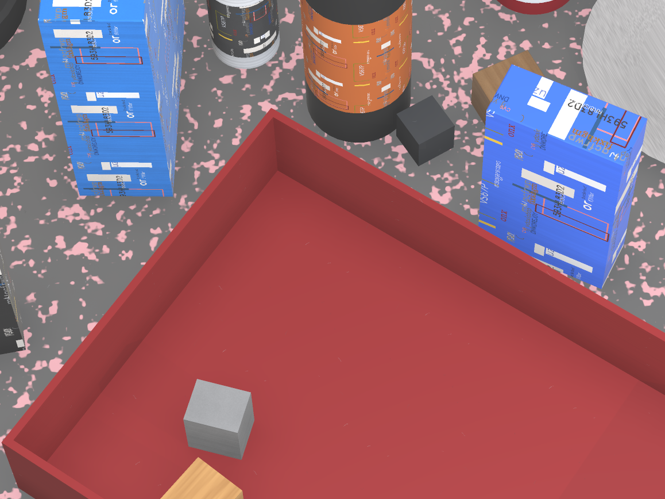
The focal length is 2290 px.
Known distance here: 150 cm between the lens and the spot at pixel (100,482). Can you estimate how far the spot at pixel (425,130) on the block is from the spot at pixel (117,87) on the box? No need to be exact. 23 cm
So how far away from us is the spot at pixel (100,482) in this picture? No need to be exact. 150 cm
